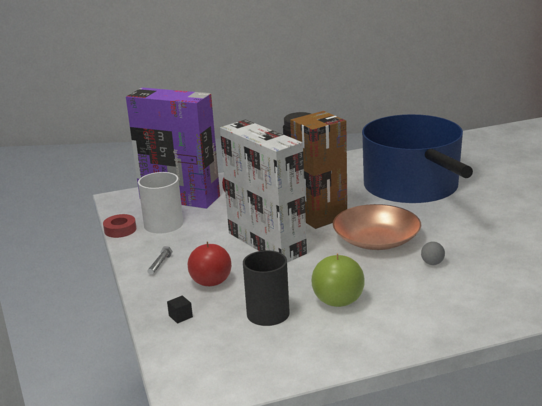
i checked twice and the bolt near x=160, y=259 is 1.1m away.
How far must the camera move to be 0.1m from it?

1m

